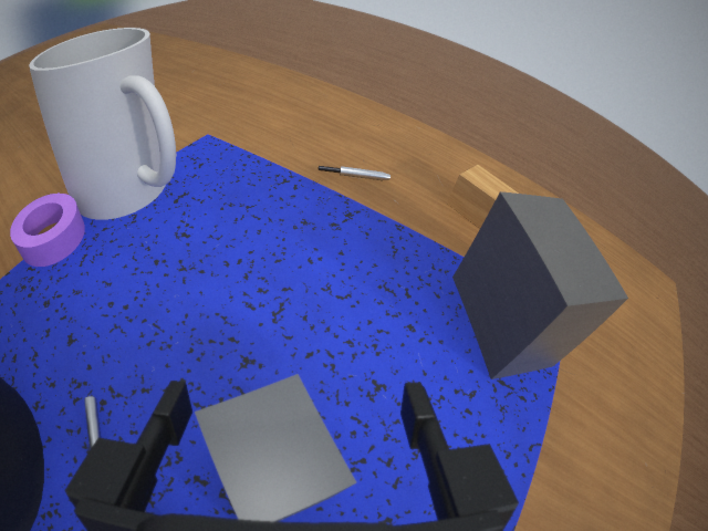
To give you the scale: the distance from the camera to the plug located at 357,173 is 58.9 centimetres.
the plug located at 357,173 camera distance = 58.9 centimetres
